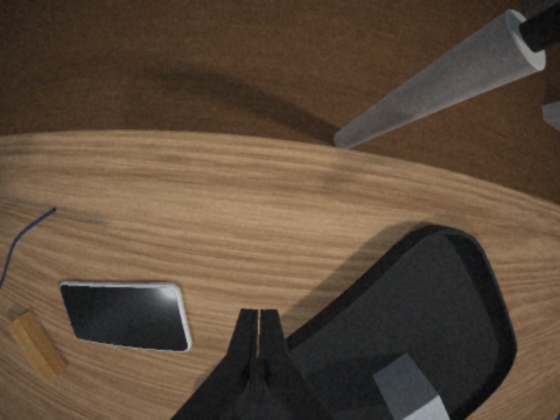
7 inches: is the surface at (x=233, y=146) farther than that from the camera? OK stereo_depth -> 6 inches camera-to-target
No.
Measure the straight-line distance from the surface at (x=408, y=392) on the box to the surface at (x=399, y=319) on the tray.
~2.2 inches.
